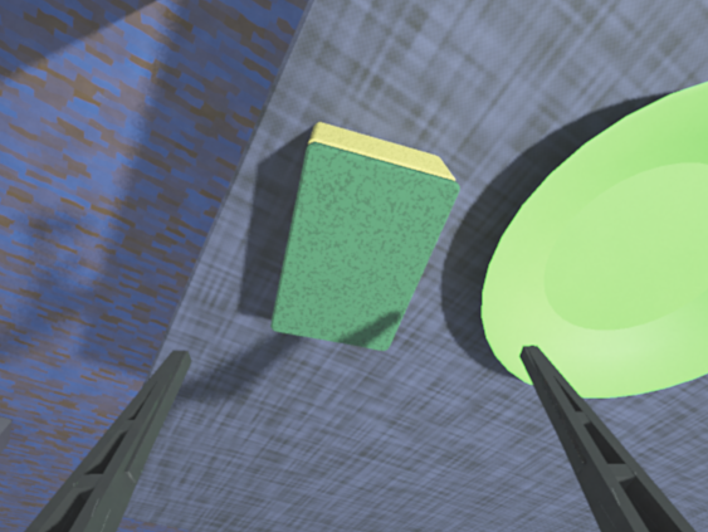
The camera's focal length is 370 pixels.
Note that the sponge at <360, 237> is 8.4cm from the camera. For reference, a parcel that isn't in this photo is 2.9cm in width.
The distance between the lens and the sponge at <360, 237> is 8.4cm.
